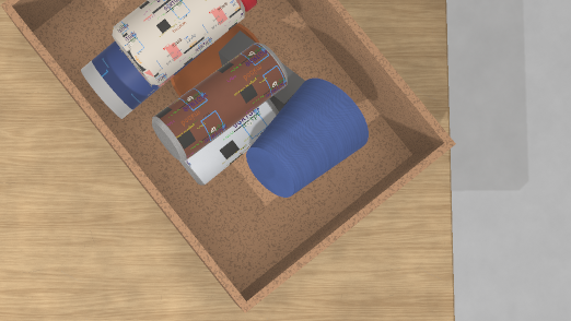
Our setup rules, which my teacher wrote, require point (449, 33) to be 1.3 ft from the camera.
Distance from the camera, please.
7.4 ft
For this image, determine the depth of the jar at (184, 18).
4.1 ft
